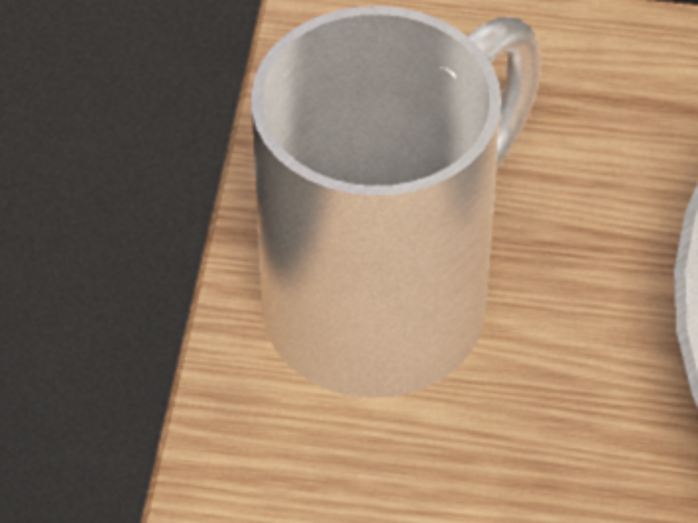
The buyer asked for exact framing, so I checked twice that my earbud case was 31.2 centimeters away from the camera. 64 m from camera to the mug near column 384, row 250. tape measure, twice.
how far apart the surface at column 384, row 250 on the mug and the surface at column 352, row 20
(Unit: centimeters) 6.7 centimeters.
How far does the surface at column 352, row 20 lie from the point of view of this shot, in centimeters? 66 centimeters.
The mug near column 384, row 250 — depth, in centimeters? 64 m can't be right. It looks like about 64 centimeters.
